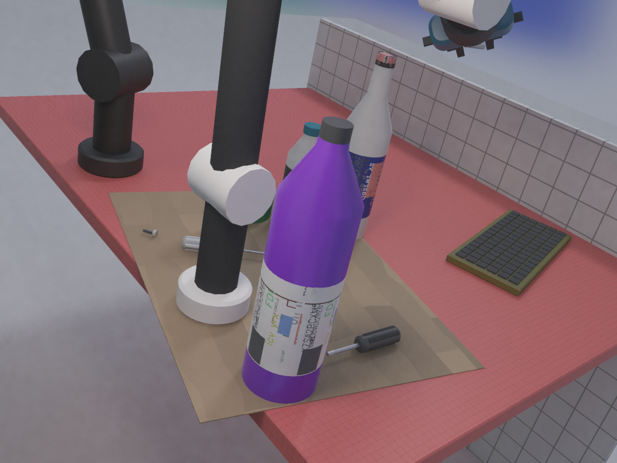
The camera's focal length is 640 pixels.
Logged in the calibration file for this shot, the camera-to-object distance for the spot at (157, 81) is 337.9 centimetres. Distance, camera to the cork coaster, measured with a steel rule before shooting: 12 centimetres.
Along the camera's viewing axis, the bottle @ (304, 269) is 57.2 centimetres out.
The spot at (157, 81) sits 337.9 centimetres from the camera.
